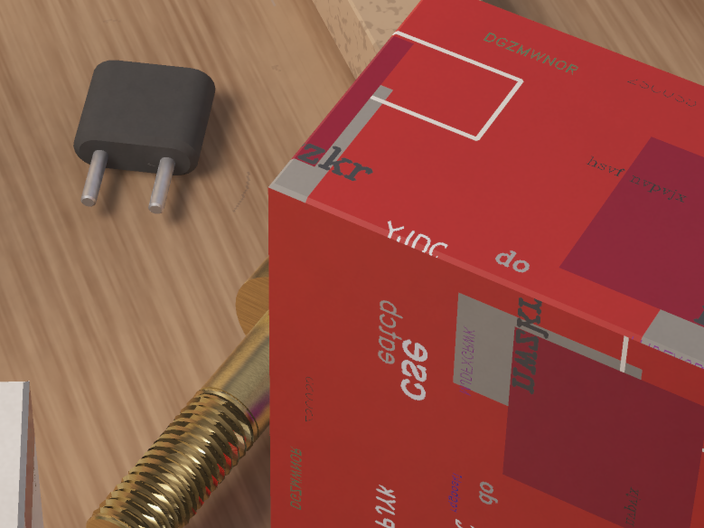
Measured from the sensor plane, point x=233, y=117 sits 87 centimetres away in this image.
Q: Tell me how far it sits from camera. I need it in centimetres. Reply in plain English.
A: In camera coordinates, point x=233, y=117 has a depth of 87 centimetres.
